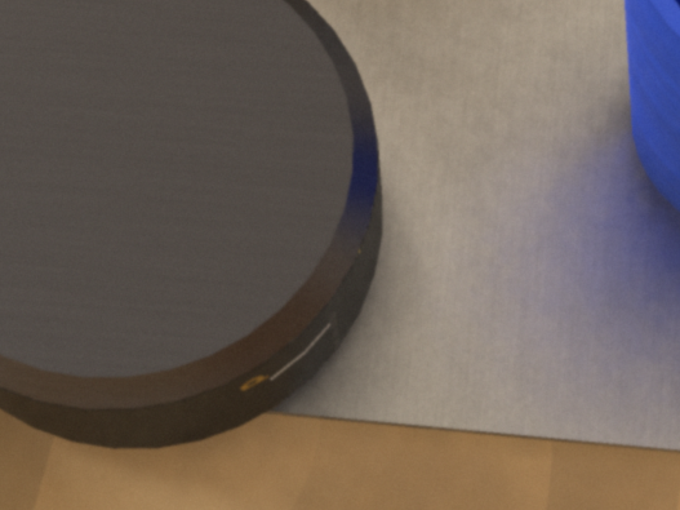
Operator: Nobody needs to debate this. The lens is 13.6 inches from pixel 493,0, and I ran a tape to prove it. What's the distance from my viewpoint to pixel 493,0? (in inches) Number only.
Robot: 13.6
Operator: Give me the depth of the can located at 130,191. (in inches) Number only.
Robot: 11.7
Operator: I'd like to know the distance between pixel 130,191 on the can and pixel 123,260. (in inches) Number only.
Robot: 0.5
